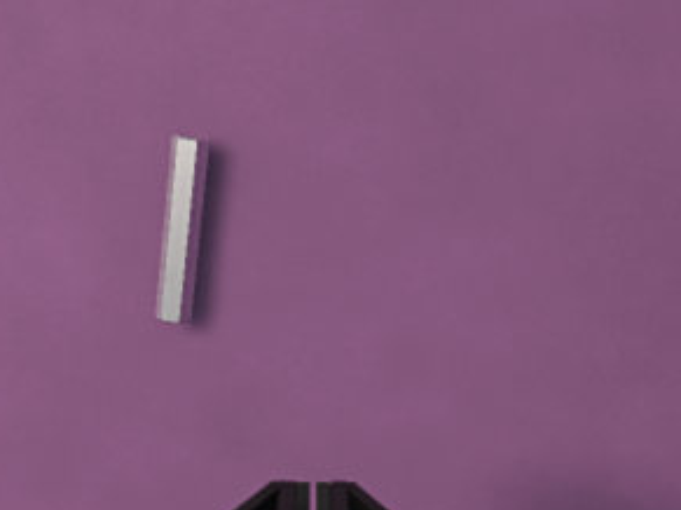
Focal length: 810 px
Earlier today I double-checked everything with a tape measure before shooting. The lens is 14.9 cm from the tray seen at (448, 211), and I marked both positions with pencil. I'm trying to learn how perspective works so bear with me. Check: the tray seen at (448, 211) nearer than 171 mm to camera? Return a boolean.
True
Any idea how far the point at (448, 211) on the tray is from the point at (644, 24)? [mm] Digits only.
45
